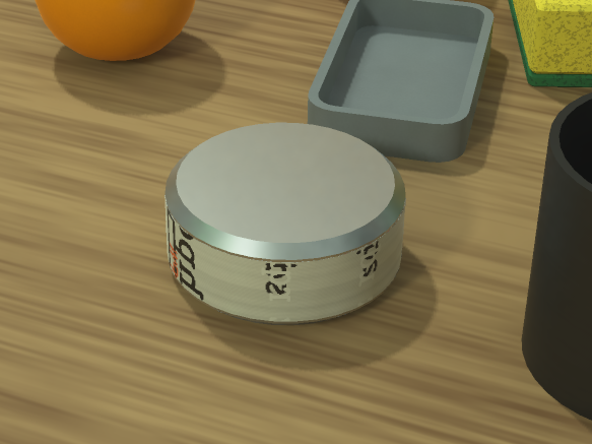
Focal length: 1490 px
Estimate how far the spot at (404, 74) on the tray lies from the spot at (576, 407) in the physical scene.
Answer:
It's about 8.6 inches.
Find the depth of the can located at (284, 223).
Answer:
Depth: 19.9 inches.
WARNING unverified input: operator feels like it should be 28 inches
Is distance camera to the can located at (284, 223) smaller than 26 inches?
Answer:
yes
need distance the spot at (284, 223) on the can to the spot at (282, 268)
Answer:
It comes to 0.7 inches.
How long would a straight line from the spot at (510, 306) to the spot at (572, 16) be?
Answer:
About 6.4 inches, straight-line.
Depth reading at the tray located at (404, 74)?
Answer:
It's 25.8 inches away.
